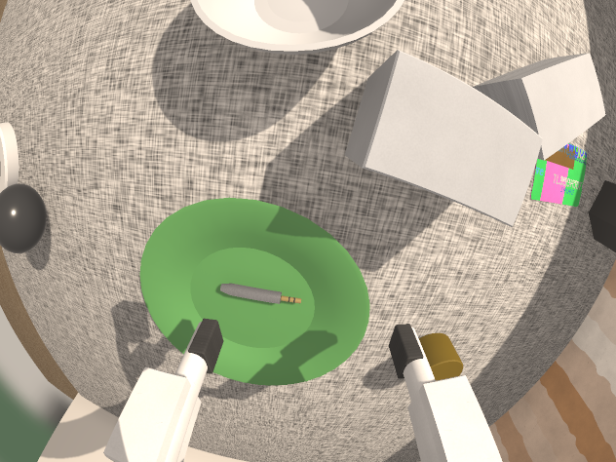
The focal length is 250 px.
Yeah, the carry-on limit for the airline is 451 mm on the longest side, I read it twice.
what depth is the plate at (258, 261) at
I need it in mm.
159 millimetres
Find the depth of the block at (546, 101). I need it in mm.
73 millimetres
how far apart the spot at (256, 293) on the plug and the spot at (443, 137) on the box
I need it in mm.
139 millimetres
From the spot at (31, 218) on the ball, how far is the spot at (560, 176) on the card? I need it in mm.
456 millimetres
